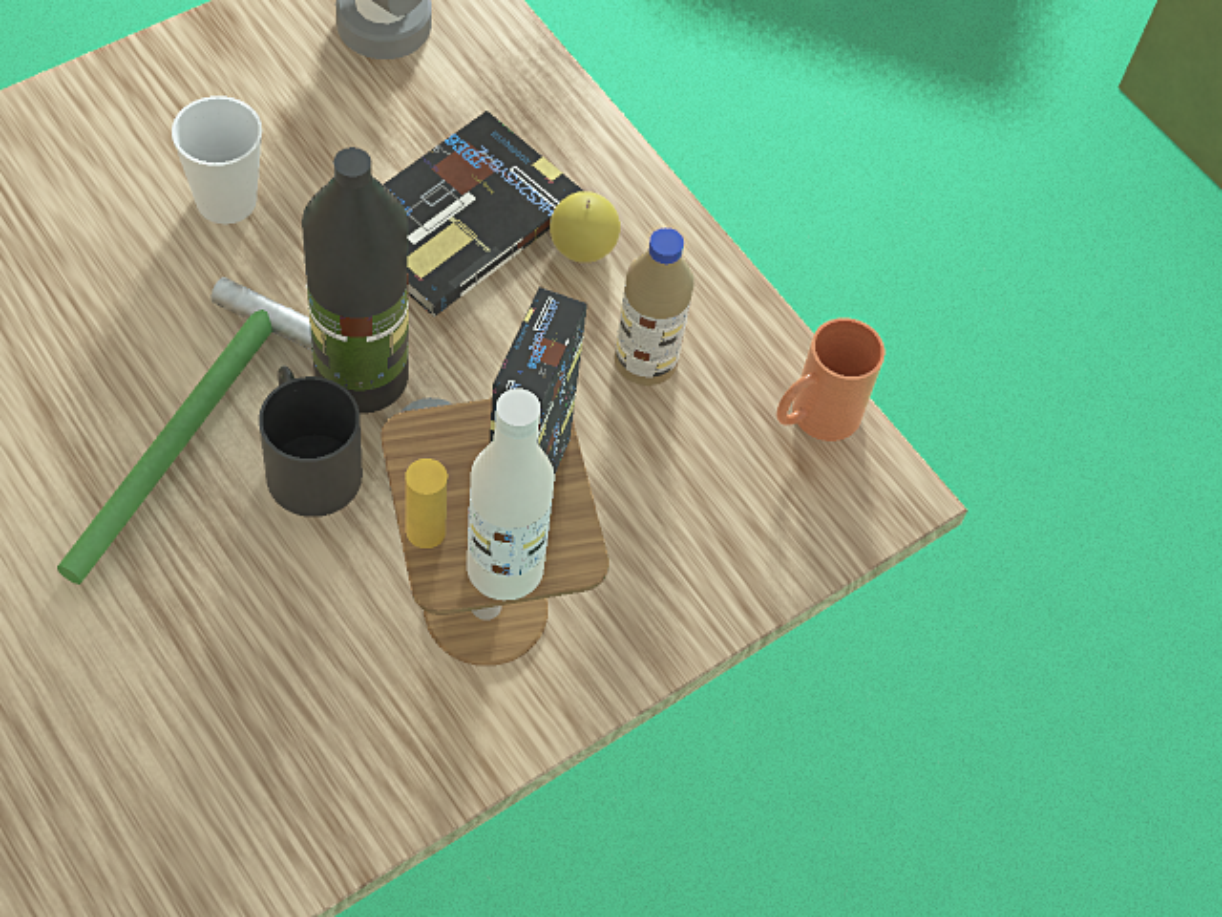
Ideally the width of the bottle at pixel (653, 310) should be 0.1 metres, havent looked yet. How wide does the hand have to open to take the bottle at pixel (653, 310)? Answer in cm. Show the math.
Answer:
Depth ≈ 178.8 cm
Edge pixels: (624, 301), (688, 312)
Size in pixels = √((688 − 624)² + (312 − 301)²) = 65 px
Focal length ≈ 1980 px
Physical size = depth × size in pixels ÷ focal length = 178.8 × 65 ÷ 1980 = 5.9 cm
